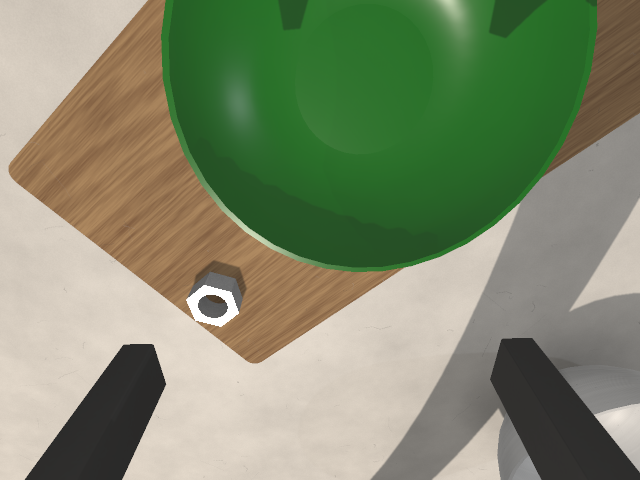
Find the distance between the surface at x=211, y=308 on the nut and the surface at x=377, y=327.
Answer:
12.9 centimeters
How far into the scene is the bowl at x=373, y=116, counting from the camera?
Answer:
20.8 centimeters
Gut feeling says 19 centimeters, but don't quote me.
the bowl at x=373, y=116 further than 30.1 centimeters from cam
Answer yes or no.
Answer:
No
